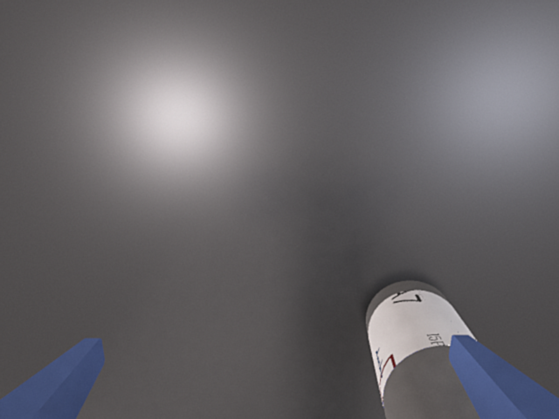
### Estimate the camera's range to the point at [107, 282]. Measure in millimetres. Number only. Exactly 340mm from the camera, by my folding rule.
340

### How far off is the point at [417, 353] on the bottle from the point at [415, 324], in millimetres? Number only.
29

